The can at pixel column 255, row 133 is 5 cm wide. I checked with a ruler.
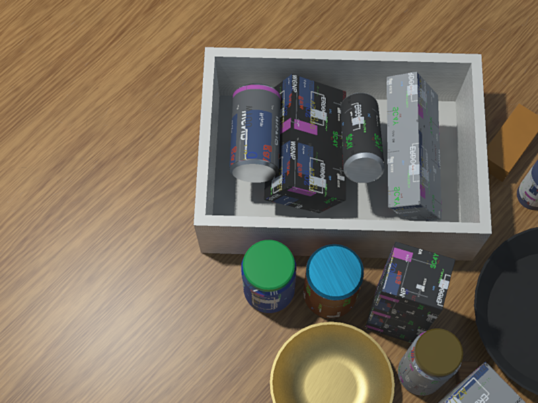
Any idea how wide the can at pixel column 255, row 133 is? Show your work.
Physical span ~ 5.0 cm (from the question)
Answer: 5.0 cm
